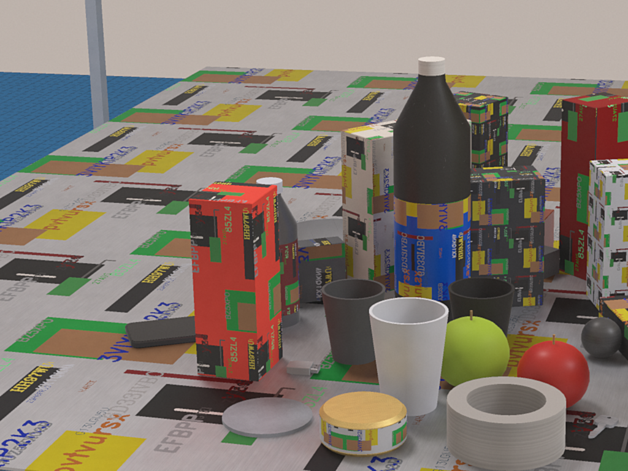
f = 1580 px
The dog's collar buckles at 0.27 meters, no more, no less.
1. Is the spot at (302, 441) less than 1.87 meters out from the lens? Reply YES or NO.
YES
